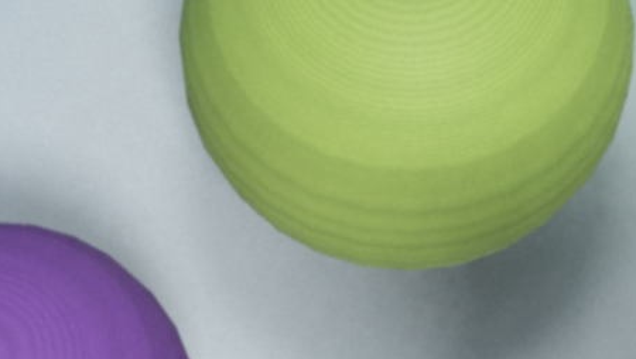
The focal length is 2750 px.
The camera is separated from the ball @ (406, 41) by 37 centimeters.
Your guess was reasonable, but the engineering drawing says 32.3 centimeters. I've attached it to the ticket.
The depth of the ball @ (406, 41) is 32.3 centimeters.
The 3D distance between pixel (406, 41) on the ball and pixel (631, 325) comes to 6.5 centimeters.
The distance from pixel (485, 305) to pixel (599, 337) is 1.6 centimeters.
